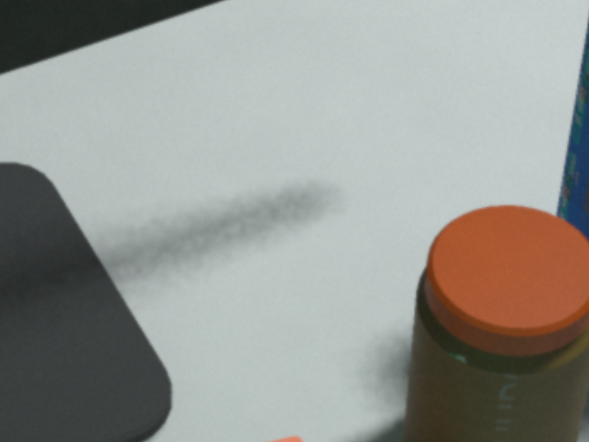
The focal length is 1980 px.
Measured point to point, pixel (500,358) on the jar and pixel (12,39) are 21.3 cm apart.
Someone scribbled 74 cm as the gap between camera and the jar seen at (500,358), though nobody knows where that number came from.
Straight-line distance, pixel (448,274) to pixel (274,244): 17.6 cm.
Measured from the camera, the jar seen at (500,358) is 70.8 cm away.
